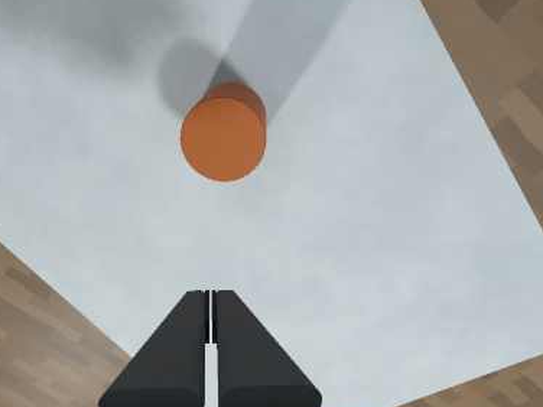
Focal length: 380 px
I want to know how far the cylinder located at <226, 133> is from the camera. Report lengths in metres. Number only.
0.213
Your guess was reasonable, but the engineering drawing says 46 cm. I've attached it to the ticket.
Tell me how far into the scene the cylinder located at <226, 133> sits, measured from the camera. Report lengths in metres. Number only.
0.46
